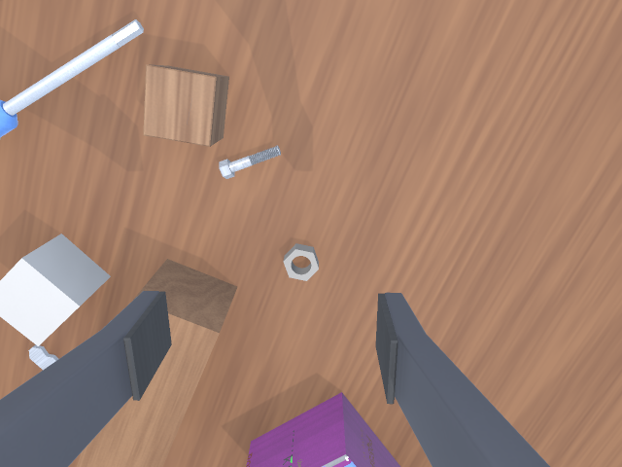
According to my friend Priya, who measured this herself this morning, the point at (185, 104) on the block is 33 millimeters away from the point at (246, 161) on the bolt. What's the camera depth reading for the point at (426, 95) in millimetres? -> It's 168 millimeters away.
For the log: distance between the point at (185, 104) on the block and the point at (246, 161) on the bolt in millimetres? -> 33 millimeters, going by the figure you gave.
